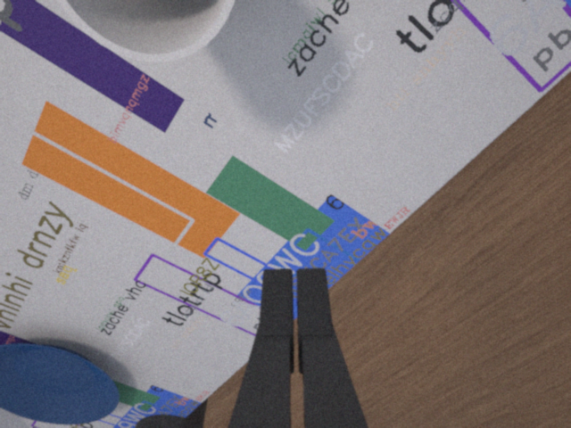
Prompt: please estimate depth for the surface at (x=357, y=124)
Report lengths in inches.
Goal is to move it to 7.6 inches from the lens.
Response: 10.6

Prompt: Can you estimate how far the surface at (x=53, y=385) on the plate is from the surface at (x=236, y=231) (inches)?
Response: 12.6

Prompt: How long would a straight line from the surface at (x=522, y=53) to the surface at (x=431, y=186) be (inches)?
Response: 4.2

